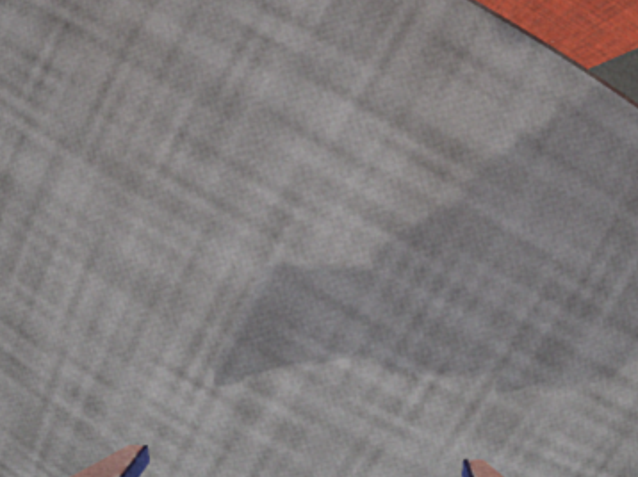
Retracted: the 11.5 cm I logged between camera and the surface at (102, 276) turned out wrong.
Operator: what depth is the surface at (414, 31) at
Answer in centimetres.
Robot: 13.4 cm
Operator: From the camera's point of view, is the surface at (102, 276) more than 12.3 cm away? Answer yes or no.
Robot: yes
